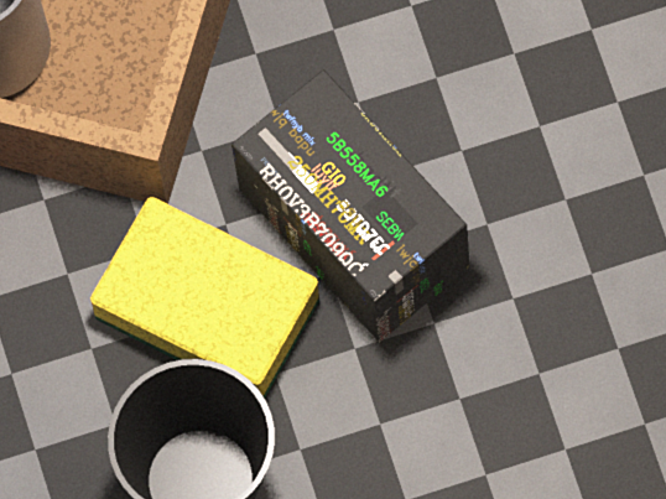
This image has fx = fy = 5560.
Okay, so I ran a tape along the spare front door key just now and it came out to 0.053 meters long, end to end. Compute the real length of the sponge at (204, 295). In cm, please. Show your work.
Depth ≈ 303.8 cm
Endpoints: (116, 254), (295, 343)
Size in the image = √((295 − 116)² + (343 − 254)²) = 200 px
Real size = depth × size in the image / focal length = 303.8 × 200 / 5560 = 10.9 cm
